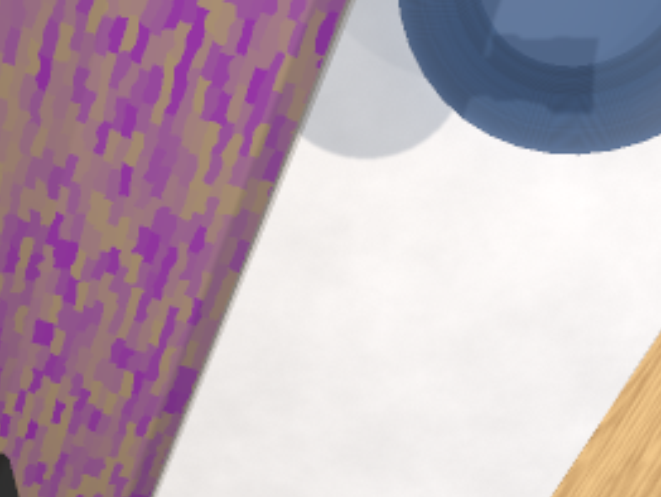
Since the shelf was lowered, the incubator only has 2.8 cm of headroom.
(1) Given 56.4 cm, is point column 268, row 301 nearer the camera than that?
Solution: Yep
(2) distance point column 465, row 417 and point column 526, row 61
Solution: 21.6 cm
